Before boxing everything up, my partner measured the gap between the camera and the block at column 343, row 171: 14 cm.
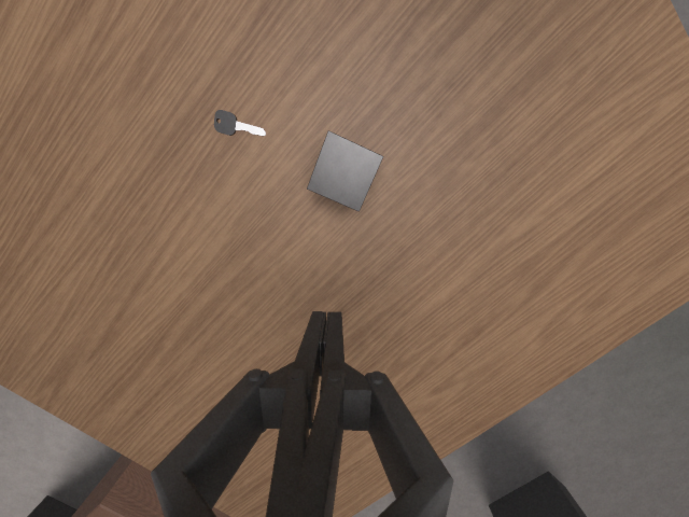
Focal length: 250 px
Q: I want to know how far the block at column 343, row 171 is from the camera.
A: 14 cm.
